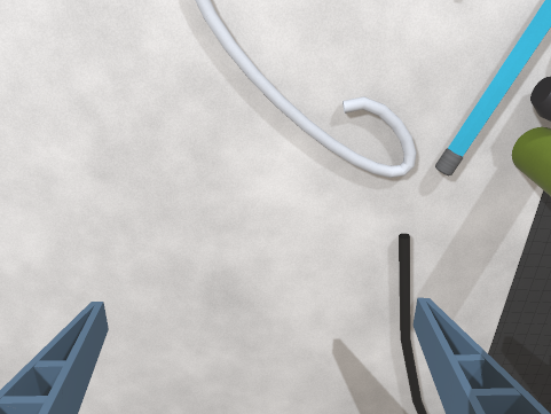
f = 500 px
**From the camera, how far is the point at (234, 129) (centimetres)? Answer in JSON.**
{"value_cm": 25}

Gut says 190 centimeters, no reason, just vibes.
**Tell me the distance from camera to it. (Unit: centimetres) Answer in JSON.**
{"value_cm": 25}

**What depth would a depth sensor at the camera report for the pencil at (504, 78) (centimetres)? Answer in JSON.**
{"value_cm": 23.2}

